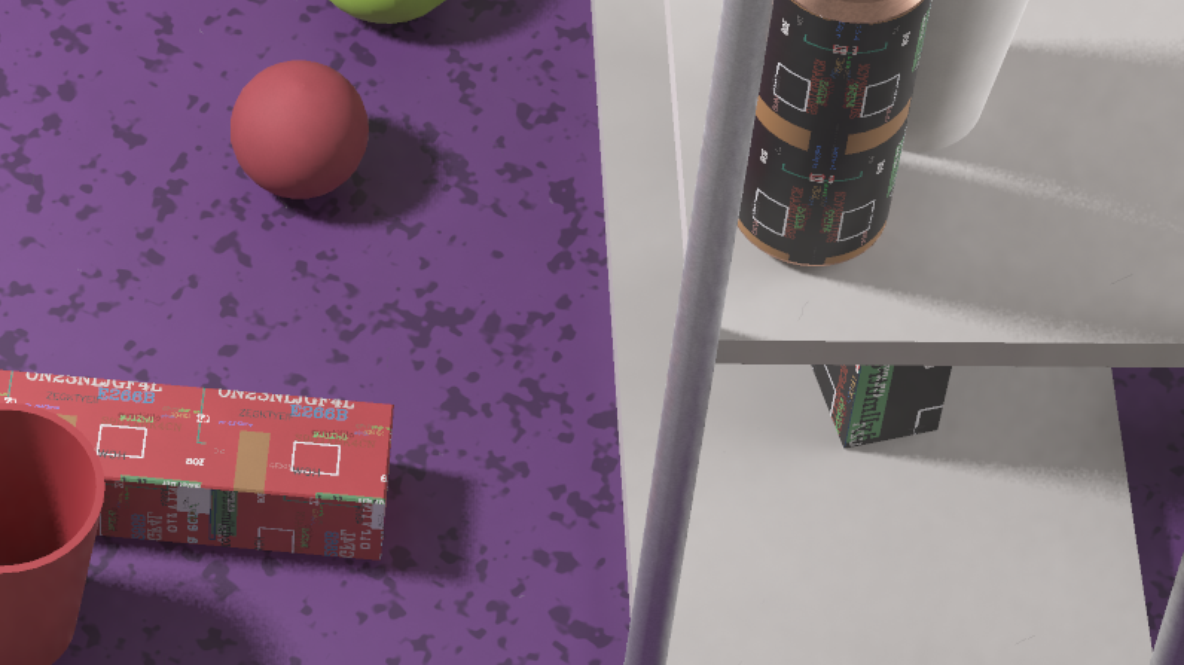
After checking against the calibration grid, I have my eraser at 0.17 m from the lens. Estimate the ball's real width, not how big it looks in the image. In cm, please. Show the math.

Depth ≈ 186.6 cm
Endpoints: (231, 130), (368, 130)
Apparent span = 368 - 231 = 137 px
Focal length ≈ 4830 px
Real span = depth · apparent span / focal length = 186.6 · 137 / 4830 = 5.3 cm
